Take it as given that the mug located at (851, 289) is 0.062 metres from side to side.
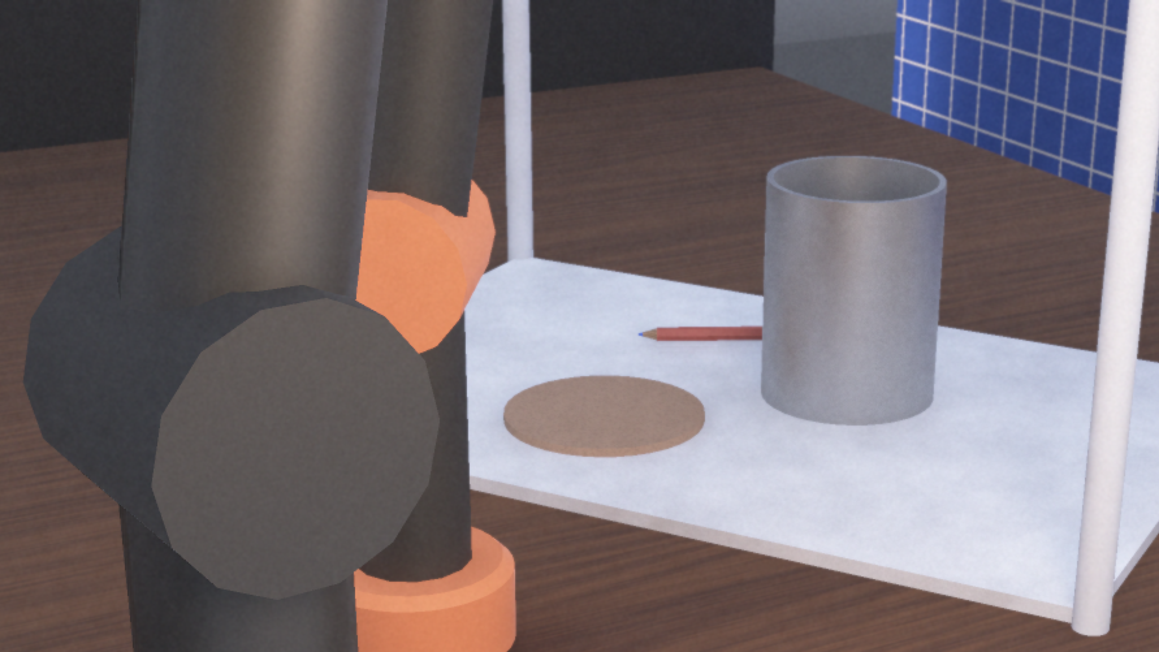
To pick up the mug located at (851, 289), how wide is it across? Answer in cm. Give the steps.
Real size ≈ 6.2 cm (your figure)
No estimate is needed, so the answer is 6.2 cm.
